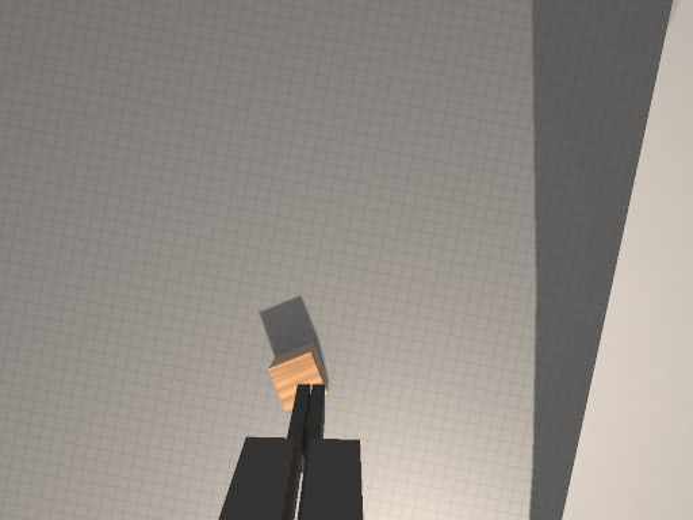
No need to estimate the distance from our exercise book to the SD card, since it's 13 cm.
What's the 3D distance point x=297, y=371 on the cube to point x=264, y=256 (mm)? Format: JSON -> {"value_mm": 102}
